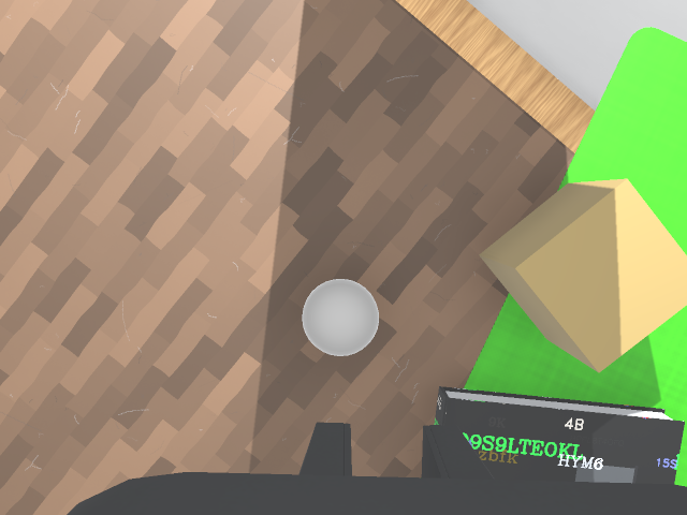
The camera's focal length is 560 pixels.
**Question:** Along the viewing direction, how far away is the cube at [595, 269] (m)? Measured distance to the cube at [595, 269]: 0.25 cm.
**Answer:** 0.25 cm can't be right. It looks like about 0.251 m.

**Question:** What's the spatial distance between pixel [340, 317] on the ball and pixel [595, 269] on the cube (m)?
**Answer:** around 0.116 m

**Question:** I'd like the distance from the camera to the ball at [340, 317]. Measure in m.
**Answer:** around 0.273 m

